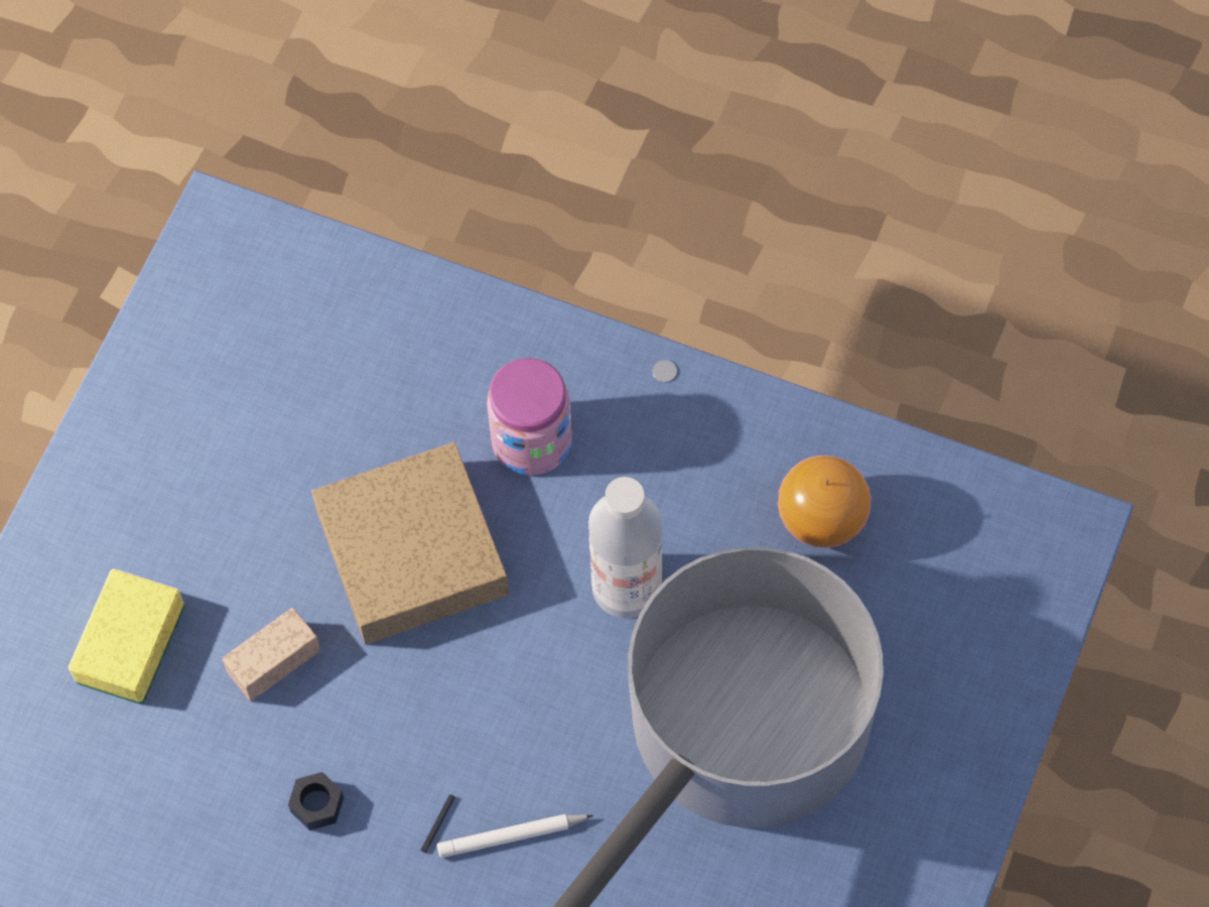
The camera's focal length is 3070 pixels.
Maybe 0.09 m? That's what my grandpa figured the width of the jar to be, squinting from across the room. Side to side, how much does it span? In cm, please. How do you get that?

Distance from the camera ~ 253.7 cm
Edges: (489, 418), (570, 413)
Size in the image = sqrt((570 - 489)**2 + (418 - 413)**2) = 81 px
Real size = distance from the camera * size in the image / focal length = 253.7 * 81 / 3070 = 6.7 cm
